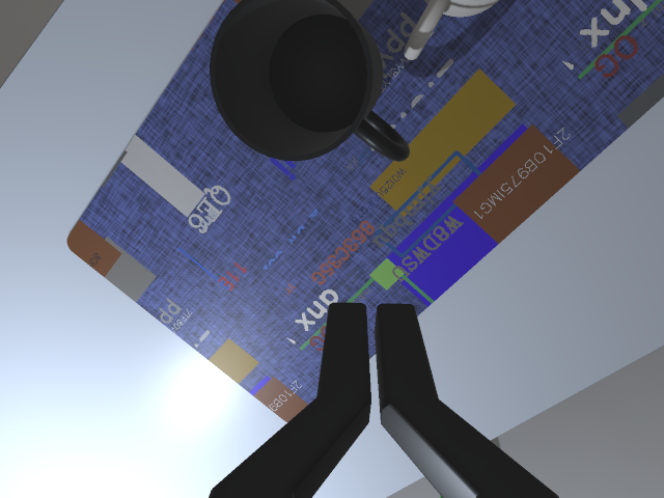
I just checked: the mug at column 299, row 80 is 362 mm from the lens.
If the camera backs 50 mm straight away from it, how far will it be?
It works out to 412 mm.
